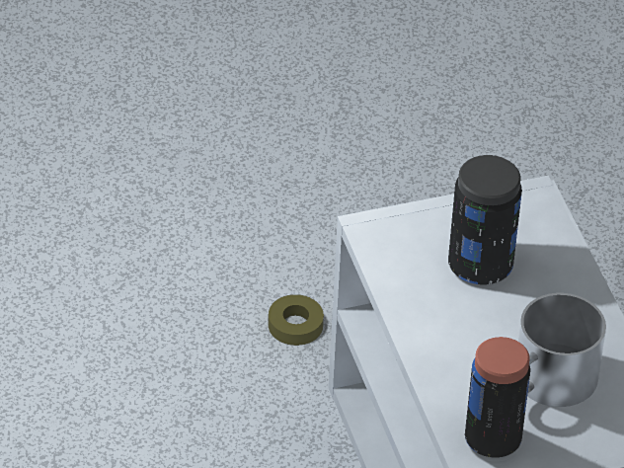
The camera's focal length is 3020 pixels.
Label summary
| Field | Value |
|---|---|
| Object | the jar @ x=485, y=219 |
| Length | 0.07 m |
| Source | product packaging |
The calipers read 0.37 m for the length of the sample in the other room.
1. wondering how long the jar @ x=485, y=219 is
0.07 m
